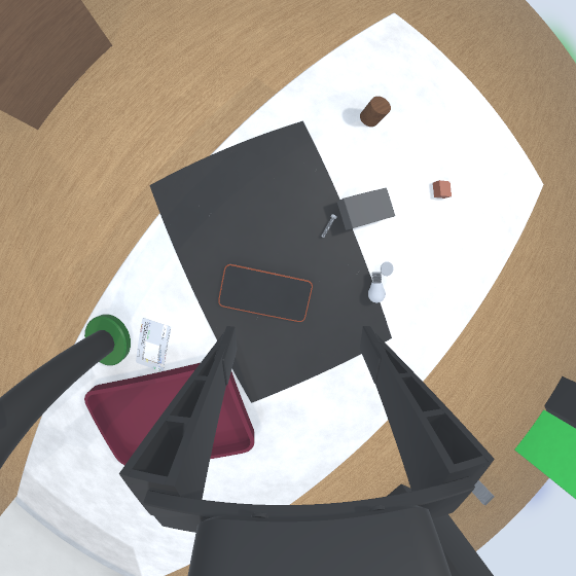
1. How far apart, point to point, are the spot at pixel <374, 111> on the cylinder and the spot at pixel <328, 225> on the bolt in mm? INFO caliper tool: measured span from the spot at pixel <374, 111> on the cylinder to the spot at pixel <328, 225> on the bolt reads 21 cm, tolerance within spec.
210 mm
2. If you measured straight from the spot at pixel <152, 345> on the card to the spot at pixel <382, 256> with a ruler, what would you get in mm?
423 mm
